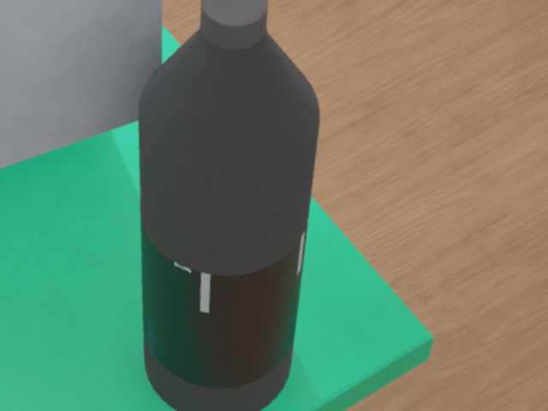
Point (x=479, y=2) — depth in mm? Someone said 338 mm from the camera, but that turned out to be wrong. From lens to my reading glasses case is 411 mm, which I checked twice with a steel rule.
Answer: 2261
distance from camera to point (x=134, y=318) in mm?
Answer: 1012
